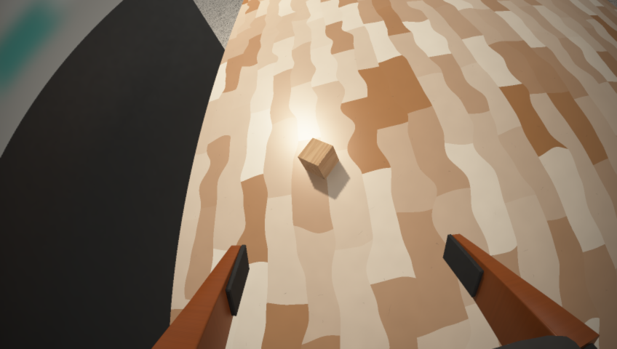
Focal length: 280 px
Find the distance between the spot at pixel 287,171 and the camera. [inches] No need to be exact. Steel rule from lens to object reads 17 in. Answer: 17
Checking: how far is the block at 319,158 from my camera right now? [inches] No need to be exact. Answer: 15
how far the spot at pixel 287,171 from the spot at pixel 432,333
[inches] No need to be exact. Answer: 12
